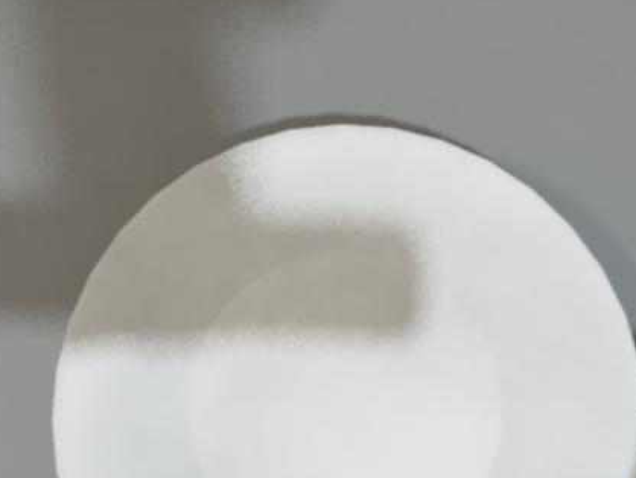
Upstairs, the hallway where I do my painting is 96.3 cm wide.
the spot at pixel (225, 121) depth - 27.9 cm
